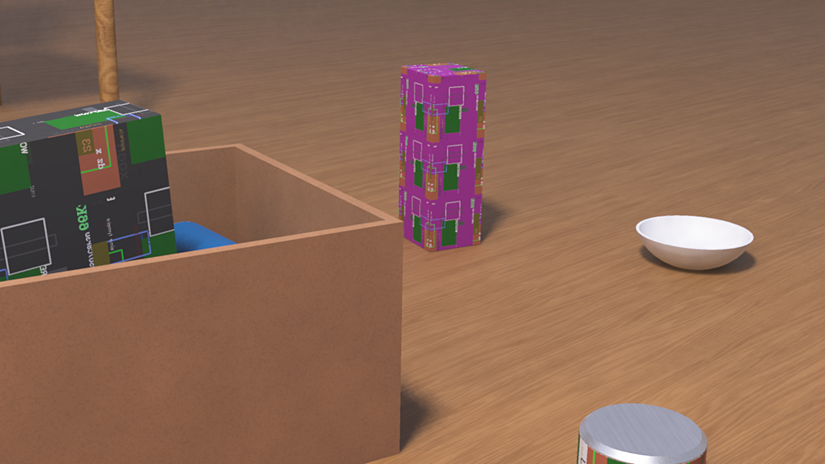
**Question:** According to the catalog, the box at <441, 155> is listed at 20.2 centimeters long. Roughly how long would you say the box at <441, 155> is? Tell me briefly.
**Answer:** That's given as 20.2 centimeters.

